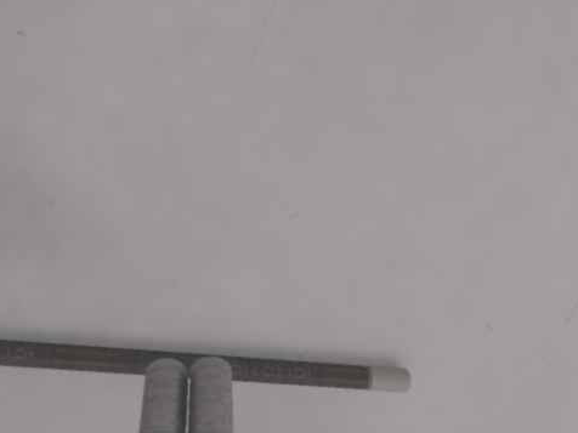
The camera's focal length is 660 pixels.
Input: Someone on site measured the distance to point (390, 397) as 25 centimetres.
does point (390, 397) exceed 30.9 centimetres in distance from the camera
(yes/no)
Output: no
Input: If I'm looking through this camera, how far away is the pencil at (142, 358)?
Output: 21.6 centimetres
